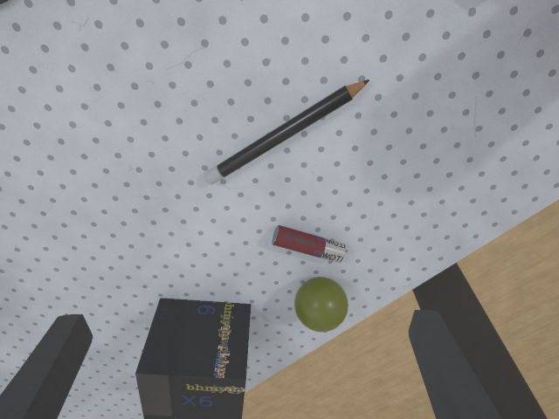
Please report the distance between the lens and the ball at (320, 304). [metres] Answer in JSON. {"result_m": 0.258}
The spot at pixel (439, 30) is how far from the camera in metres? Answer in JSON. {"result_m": 0.19}
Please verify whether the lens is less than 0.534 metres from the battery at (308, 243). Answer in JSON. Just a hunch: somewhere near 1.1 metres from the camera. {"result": true}
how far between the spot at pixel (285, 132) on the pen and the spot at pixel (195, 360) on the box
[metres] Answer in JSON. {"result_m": 0.168}
